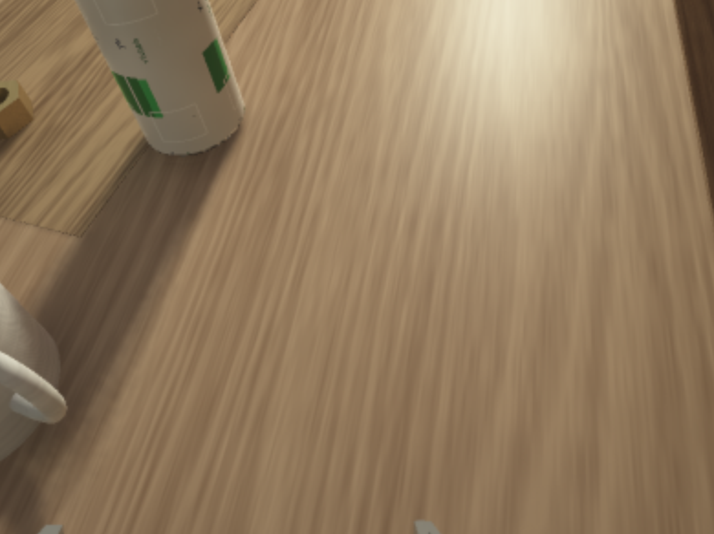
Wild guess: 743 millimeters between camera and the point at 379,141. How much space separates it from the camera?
~370 millimeters

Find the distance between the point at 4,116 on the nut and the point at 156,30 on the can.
~172 millimeters

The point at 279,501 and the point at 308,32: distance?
~319 millimeters

